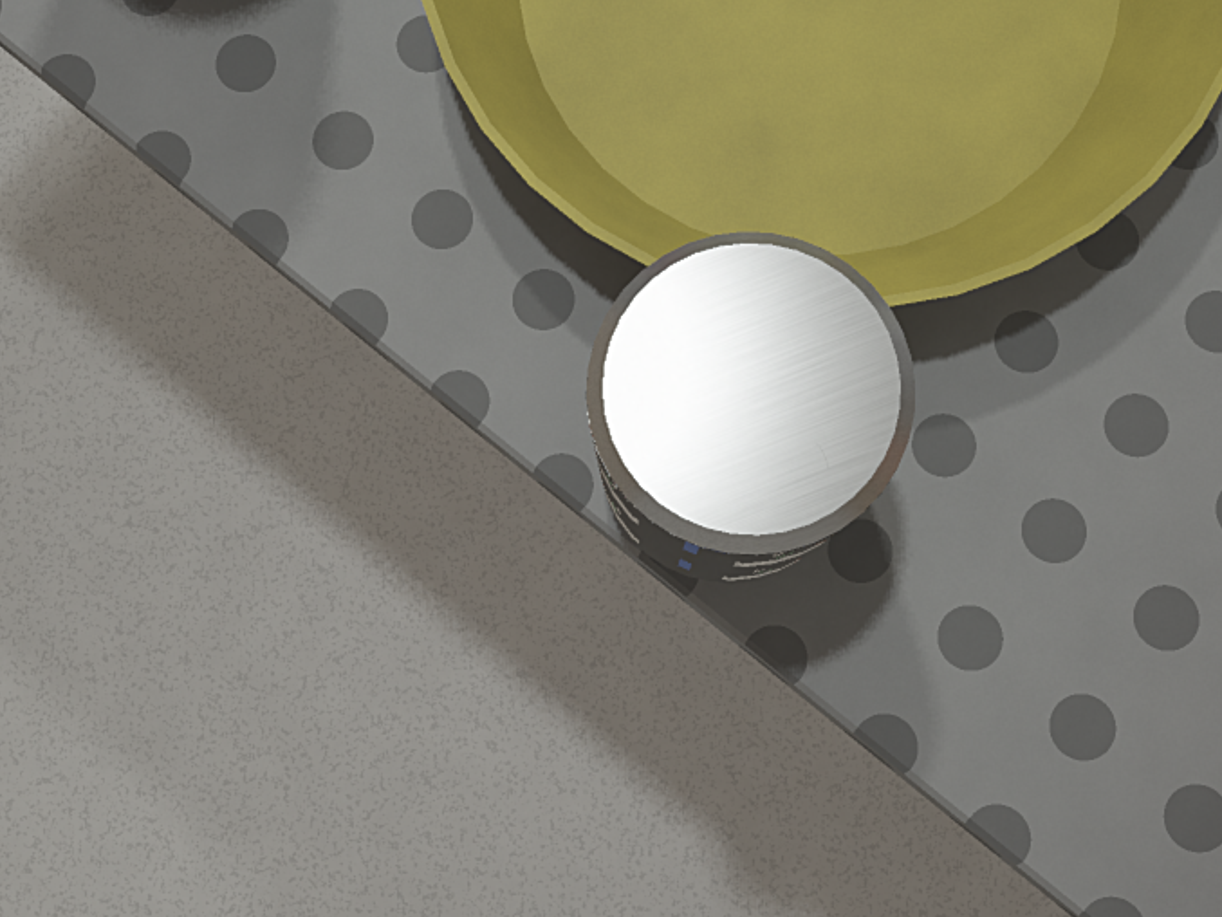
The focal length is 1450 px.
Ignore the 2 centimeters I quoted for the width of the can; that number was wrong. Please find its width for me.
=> My estimate is 7.4 centimeters.
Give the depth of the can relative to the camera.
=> Estimated at 32.2 centimeters.
